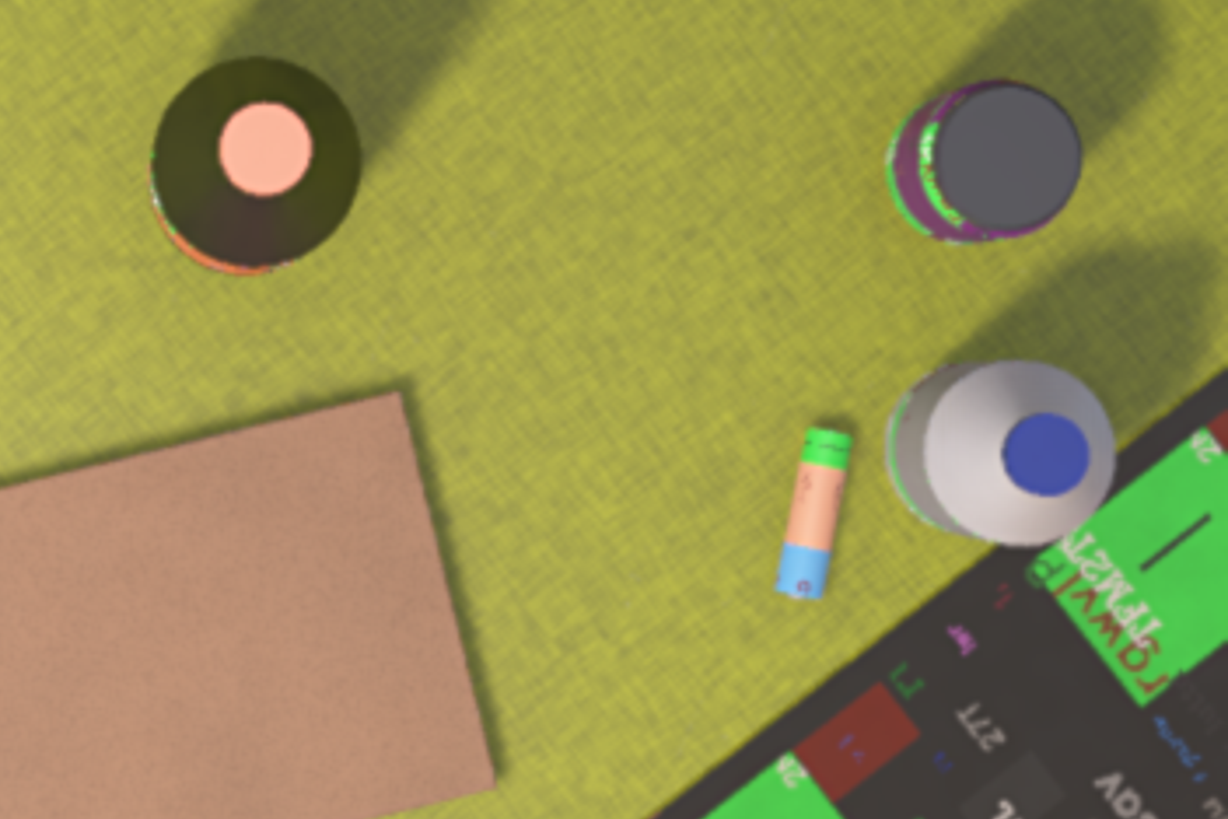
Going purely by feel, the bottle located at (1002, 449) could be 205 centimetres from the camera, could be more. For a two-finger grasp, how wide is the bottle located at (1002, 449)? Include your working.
Distance from the camera ≈ 200.8 cm
Edges: (1000, 362), (1000, 540)
Apparent size = 540 - 362 = 178 px
Focal length ≈ 5450 px
Real size = distance from the camera × apparent size / focal length = 200.8 × 178 / 5450 = 6.6 cm
